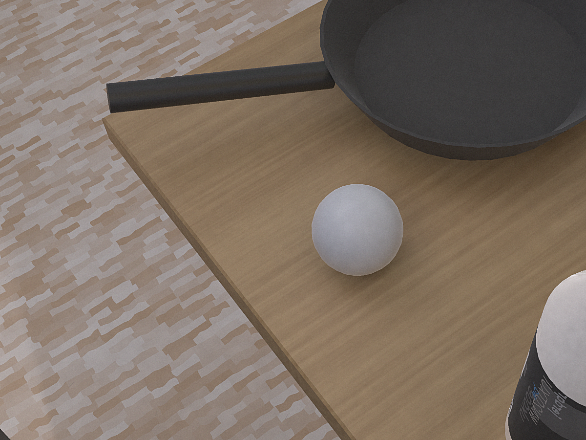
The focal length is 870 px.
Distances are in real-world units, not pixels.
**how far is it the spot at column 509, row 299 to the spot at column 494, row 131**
5.7 inches.

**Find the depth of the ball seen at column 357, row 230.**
22.2 inches.

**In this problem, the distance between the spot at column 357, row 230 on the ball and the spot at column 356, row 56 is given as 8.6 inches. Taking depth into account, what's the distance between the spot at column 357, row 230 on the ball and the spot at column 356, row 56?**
8.6 inches.

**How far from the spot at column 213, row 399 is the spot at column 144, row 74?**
29.3 inches.

